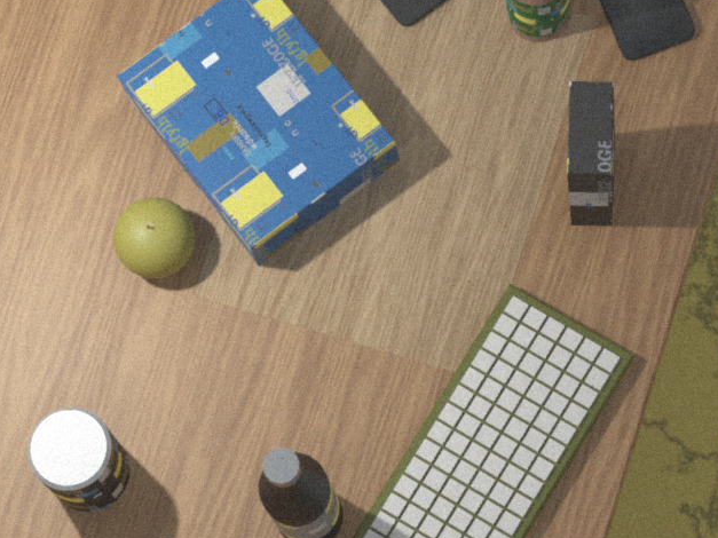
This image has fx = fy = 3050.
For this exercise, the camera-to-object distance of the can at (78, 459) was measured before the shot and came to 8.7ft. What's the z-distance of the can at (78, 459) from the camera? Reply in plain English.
The distance between the lens and the can at (78, 459) is 8.7ft.
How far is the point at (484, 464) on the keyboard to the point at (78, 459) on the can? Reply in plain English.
In the real scene, the point at (484, 464) on the keyboard and the point at (78, 459) on the can are separated by 1.2ft, point to point.
